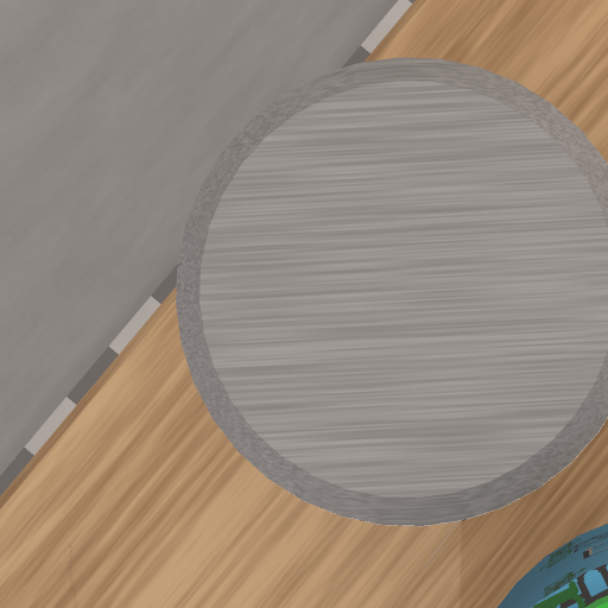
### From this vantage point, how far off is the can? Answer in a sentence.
In camera coordinates, the can has a depth of 30.9 centimetres.

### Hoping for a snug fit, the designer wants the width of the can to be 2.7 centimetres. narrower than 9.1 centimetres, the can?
Yes.

